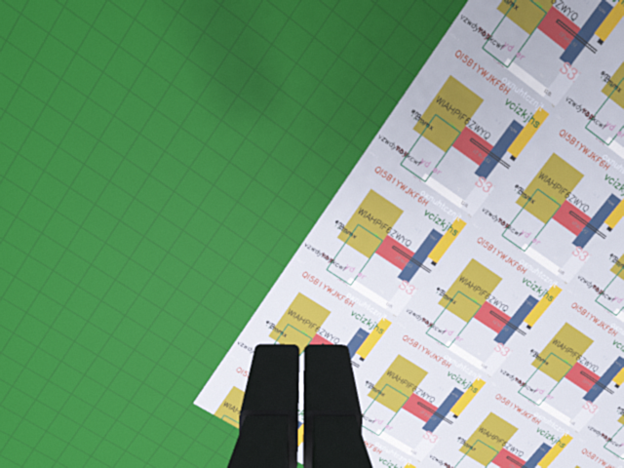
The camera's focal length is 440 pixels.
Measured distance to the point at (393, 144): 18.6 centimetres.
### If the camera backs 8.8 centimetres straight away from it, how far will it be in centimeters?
It works out to 27.4 centimetres.

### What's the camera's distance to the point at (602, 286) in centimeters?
20.2 centimetres from the camera.

